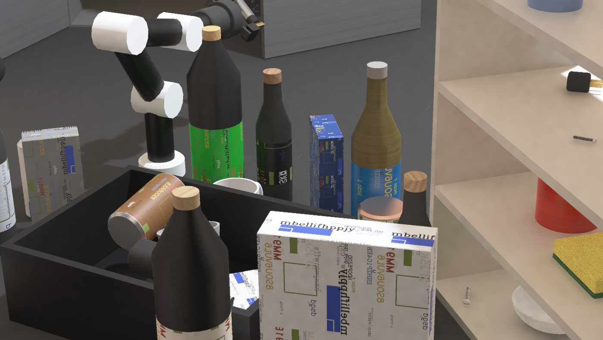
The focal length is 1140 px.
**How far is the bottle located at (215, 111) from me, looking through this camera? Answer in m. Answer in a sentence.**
That's 1.828m.

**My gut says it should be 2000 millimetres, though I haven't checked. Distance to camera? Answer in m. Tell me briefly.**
Around 1.828m.

